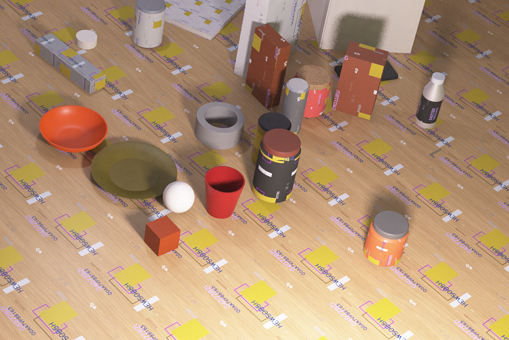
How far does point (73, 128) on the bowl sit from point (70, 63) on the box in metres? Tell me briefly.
0.2m or so.
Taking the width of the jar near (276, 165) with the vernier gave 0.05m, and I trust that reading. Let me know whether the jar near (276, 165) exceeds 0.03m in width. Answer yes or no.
yes
